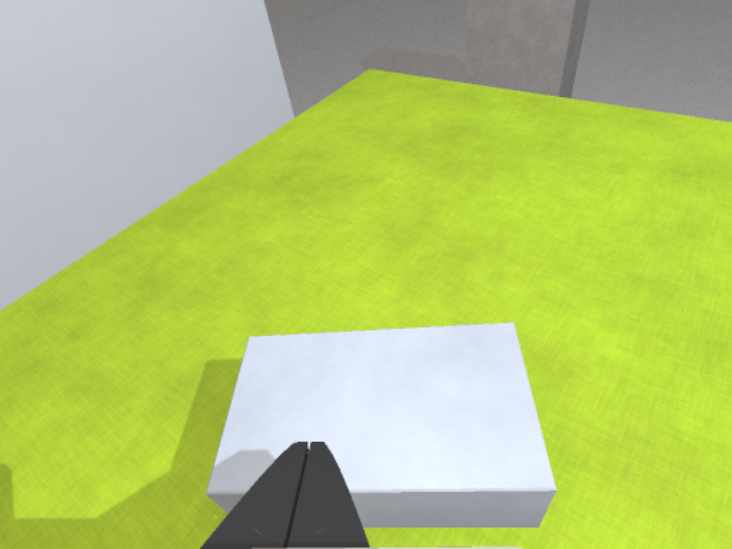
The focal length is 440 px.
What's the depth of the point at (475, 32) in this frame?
Measured from the camera, the point at (475, 32) is 1693 millimeters away.

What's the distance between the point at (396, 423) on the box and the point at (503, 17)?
The straight-line distance between the point at (396, 423) on the box and the point at (503, 17) is 1799 millimeters.

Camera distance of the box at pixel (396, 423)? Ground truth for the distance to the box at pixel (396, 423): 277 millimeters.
The range from the camera to the box at pixel (396, 423) is 277 millimeters.

